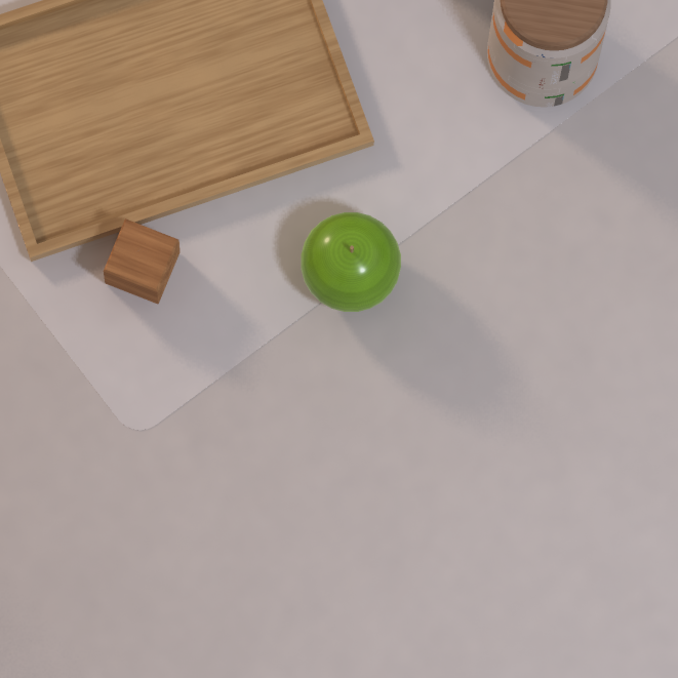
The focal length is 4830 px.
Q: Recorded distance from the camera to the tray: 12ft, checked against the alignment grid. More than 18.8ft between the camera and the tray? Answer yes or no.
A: no
